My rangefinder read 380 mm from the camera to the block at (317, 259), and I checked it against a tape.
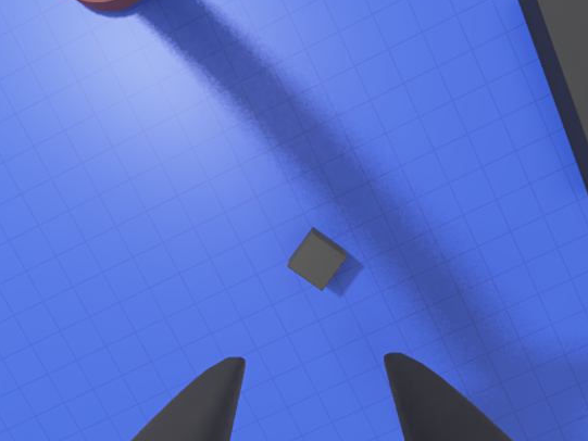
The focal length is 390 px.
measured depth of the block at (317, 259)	380 mm
